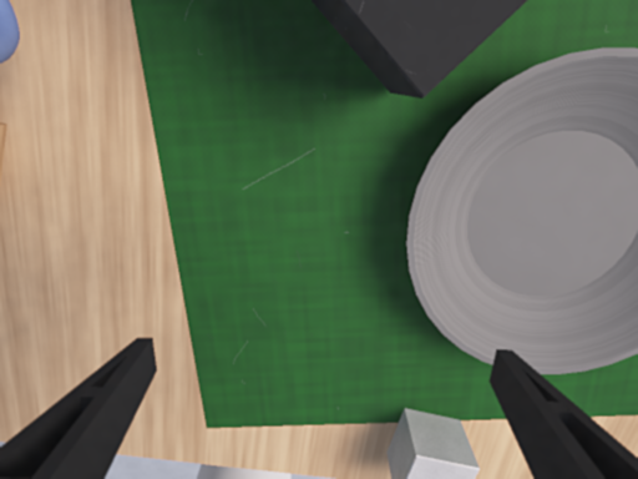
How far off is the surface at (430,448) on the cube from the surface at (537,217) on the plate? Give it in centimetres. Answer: 13.4 cm.
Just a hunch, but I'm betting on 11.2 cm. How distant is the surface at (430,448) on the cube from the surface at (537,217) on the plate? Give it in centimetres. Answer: 13.4 cm.
